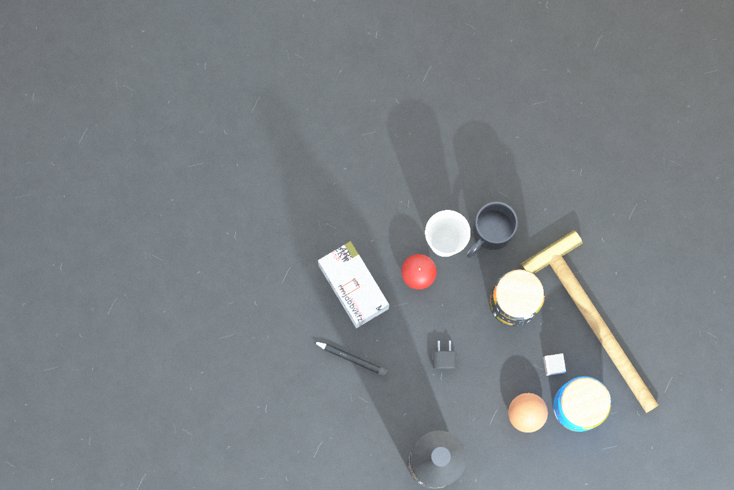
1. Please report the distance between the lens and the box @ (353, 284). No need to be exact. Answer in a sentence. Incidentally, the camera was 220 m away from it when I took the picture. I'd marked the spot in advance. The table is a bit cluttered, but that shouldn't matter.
Roughly 3.3 m. The 220 m figure must have the wrong number or unit.
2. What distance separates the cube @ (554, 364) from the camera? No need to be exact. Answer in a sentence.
I'd estimate 3.4 m.
